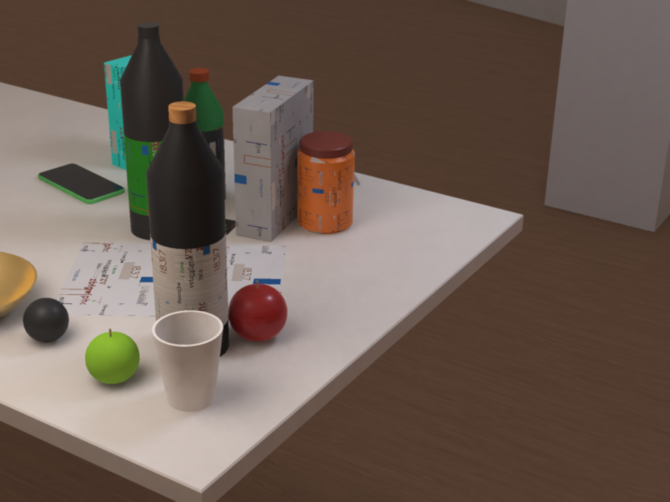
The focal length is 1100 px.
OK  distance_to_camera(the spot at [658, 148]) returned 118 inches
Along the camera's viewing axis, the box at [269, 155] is 59.5 inches out.
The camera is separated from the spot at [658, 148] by 118 inches.
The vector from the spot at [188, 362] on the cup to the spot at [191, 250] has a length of 5.1 inches.
